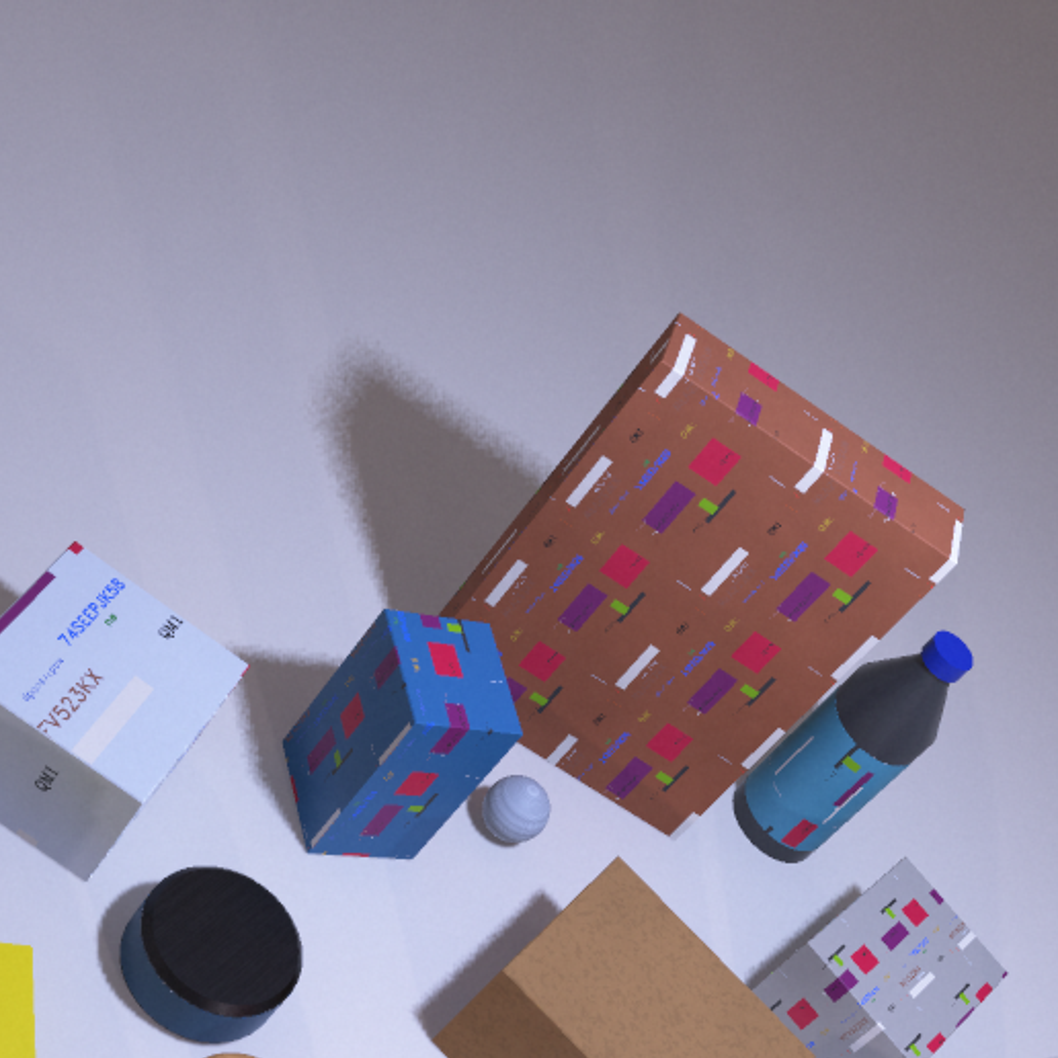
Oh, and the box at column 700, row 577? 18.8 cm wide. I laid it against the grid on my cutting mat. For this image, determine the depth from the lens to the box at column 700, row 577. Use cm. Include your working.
Physical span = 18.8 cm (your figure)
Opposite edges: (550, 474), (824, 692)
Span in the image = sqrt((824 - 550)^2 + (692 - 474)^2) = 350 px
Focal length ≈ 2060 px
Depth = focal length * physical span / span in the image = 2060 * 18.8 / 350 = 110.7 cm
